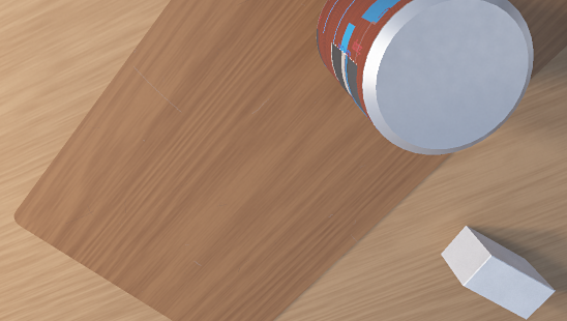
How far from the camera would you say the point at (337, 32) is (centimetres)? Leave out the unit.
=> 25.7
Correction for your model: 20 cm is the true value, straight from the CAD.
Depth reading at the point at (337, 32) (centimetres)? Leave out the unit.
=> 20
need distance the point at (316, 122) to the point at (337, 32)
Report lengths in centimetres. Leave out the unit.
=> 6.9
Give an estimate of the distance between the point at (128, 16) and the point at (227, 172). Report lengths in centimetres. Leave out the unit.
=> 9
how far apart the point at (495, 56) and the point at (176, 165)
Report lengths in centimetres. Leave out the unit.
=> 16
